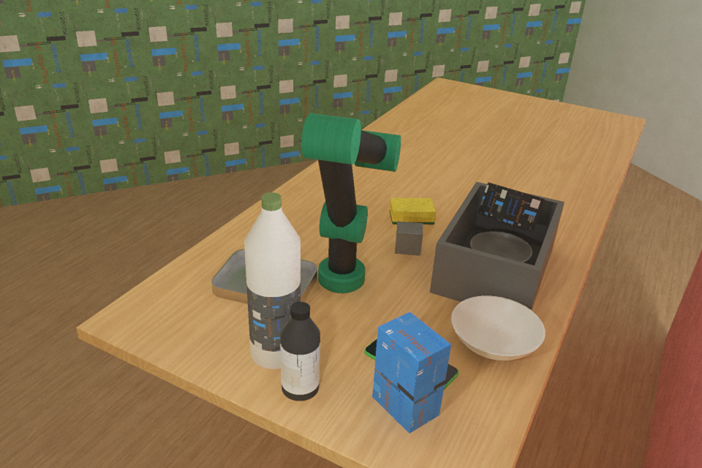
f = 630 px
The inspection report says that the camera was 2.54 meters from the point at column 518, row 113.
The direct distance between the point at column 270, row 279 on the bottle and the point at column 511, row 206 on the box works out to 0.66 meters.
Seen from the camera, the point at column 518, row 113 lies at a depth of 2.54 meters.
